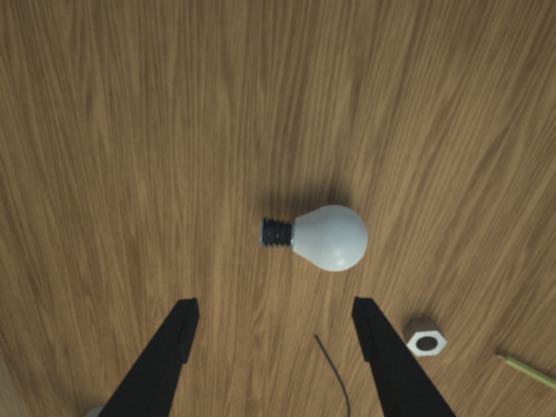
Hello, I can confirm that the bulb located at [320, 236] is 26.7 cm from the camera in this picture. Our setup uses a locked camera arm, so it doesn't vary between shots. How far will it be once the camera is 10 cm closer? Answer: 16.7 cm
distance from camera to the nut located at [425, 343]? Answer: 37.3 cm
